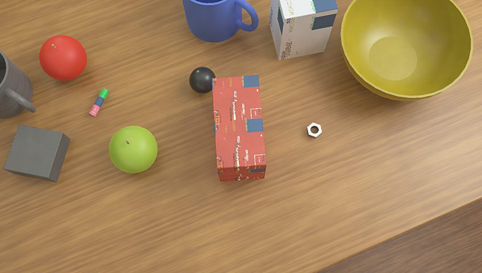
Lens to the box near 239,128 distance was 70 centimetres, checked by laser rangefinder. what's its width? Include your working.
Distance ≈ 70.0 cm (your figure)
Opposite edges: (214, 130), (262, 126)
Apparent size = √((262 - 214)² + (130 - 126)²) = 48 px
Focal length ≈ 480 px
Physical size = distance × apparent size / focal length = 70.0 × 48 / 480 = 7.0 cm
